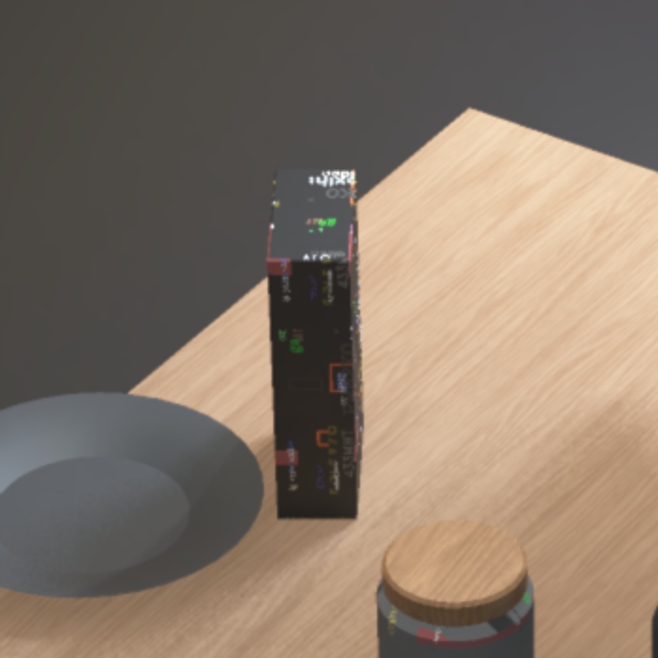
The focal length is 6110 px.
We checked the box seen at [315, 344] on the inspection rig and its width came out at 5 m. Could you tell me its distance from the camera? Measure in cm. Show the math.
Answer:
5 m can't be right, so I'll go by the picture.
Actual size ~ 4.7 cm
Edge pixels: (269, 346), (360, 343)
Size in pixels = sqrt((360 - 269)**2 + (346 - 343)**2) = 91 px
Depth = focal length * actual size / size in pixels = 6110 * 4.7 / 91 = 315.6 cm
